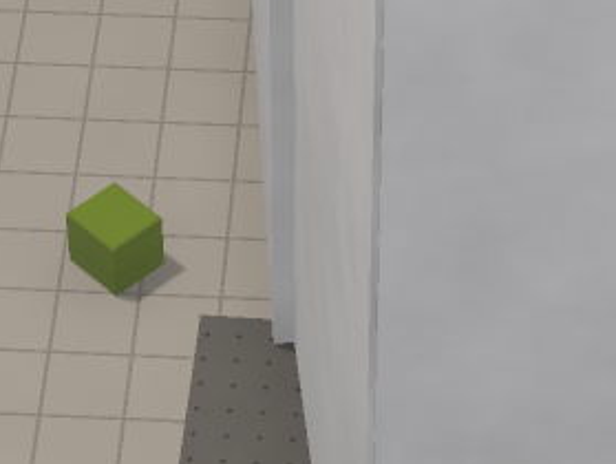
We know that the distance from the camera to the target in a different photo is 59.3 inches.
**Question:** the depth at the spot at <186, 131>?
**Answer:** 70.1 inches

